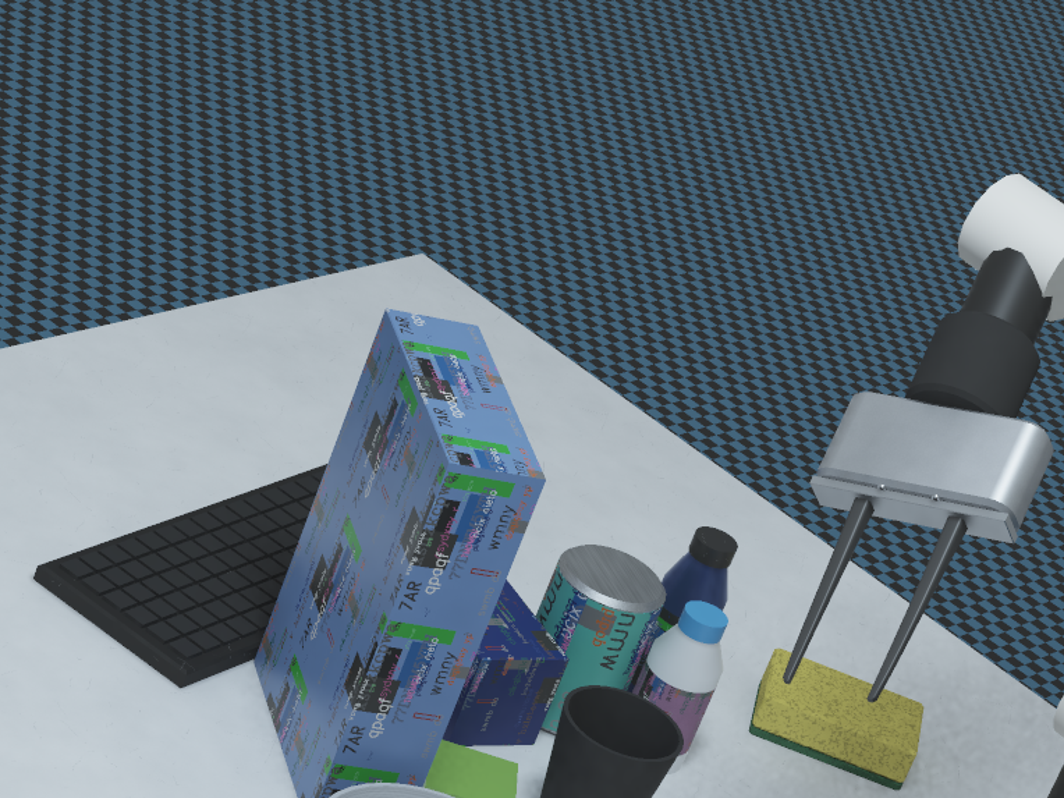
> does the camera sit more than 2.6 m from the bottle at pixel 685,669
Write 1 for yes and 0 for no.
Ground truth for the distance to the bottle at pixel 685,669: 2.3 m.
0
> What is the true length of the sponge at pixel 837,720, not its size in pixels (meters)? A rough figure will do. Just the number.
0.1
